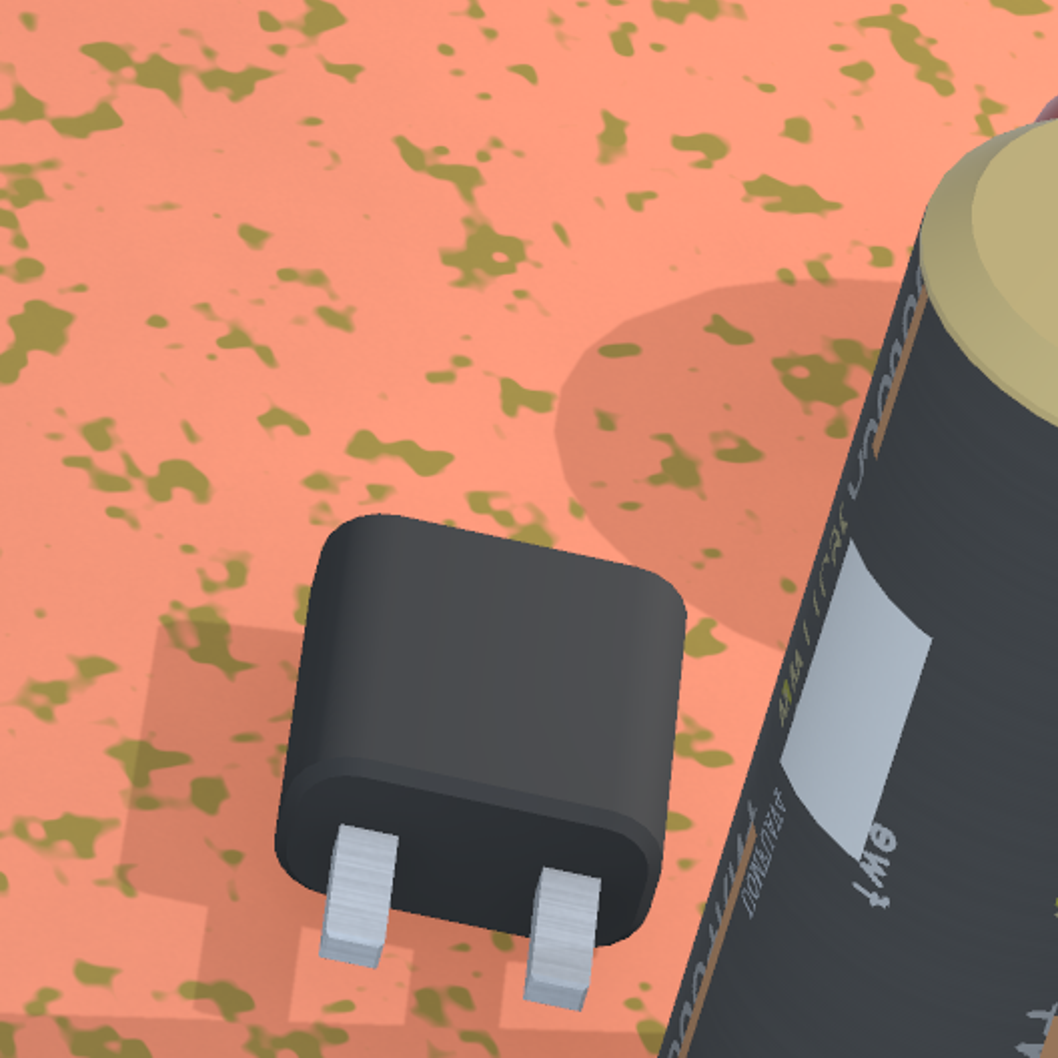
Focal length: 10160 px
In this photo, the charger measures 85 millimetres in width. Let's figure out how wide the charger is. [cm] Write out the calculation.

Actual size ≈ 8.5 cm (given)
Answer: 8.5 cm
